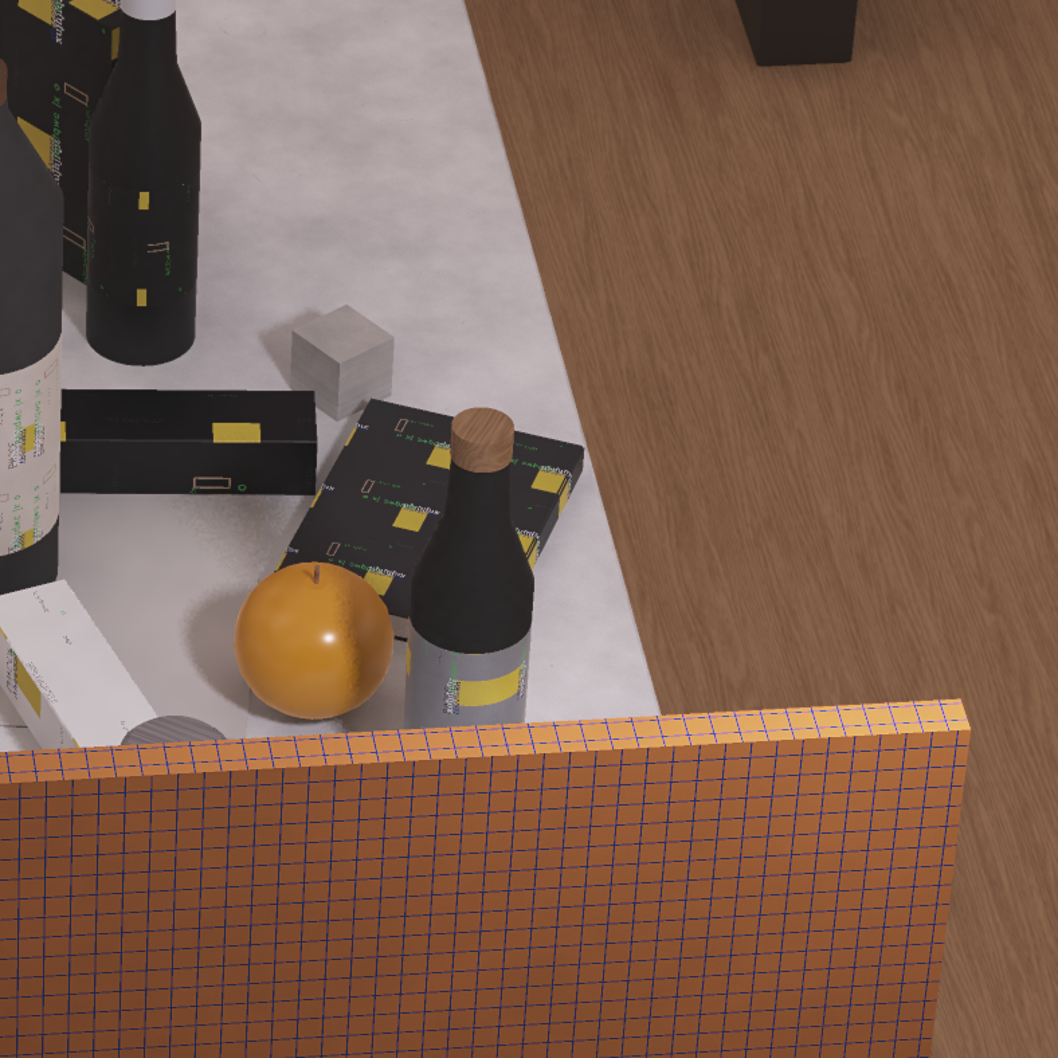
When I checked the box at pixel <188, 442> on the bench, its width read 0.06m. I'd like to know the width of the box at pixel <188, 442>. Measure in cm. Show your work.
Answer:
Physical size ≈ 6.0 cm, as given
There's nothing to calculate: the width is 6.0 cm.
